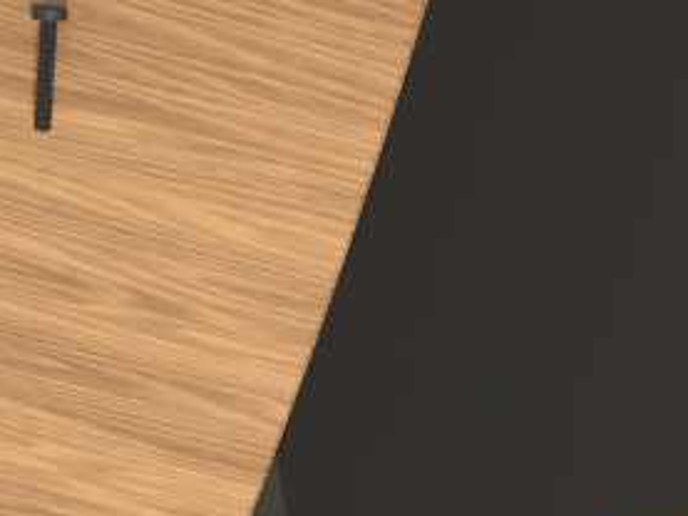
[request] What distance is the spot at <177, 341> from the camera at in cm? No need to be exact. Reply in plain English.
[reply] Around 34 cm.
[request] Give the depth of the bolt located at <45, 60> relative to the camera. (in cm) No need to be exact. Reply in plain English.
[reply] Somewhere near 30 cm.
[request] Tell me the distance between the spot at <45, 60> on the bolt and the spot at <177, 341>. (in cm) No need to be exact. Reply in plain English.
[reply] Close to 10 cm.
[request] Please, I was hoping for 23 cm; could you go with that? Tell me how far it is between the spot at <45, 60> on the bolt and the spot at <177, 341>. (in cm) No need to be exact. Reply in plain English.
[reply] Just about 10 cm.
